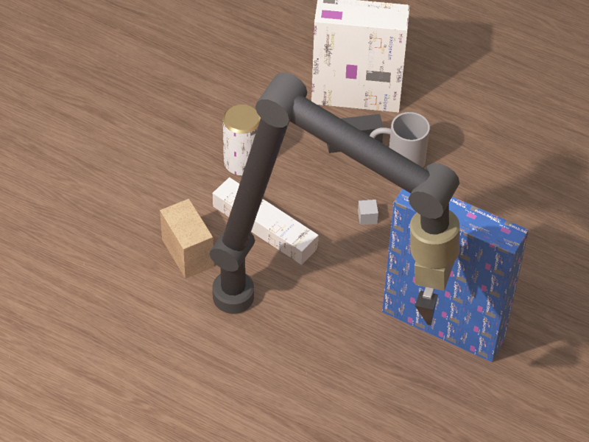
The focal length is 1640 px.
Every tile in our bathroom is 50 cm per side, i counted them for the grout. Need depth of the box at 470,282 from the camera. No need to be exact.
253 cm from the camera.
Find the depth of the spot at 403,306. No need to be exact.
267 cm from the camera.
